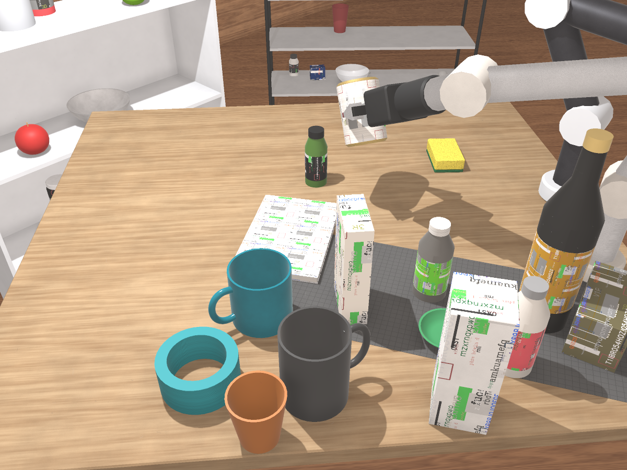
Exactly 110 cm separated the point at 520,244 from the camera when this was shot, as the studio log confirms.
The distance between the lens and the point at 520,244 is 110 cm.
